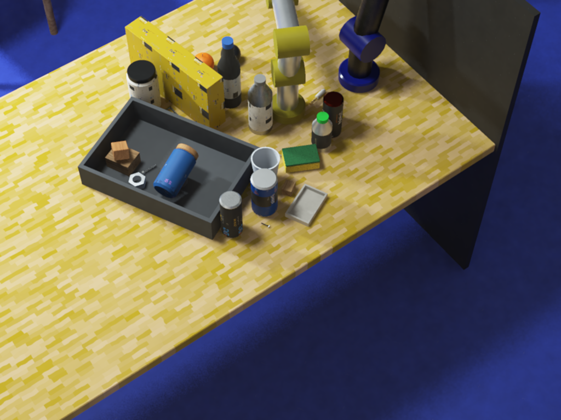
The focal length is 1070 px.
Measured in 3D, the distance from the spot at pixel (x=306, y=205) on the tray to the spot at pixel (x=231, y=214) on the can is 0.23m.
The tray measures 0.07m across.
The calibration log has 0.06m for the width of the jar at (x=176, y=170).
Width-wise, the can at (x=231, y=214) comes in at 0.05m.
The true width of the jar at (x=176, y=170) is 0.06m.
